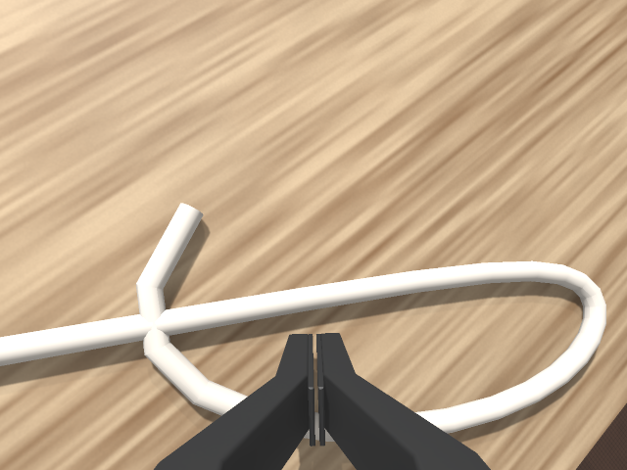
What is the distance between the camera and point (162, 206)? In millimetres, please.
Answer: 114 millimeters
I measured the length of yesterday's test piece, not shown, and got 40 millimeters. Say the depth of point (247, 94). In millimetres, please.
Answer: 125 millimeters
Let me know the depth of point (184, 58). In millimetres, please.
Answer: 122 millimeters
